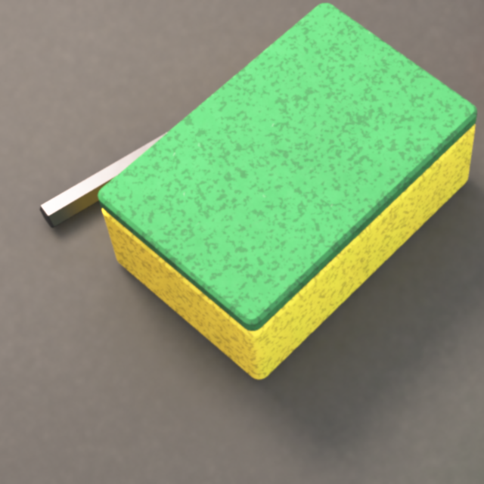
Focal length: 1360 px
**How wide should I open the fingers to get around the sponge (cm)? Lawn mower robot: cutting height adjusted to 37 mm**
About 6.8 cm across.

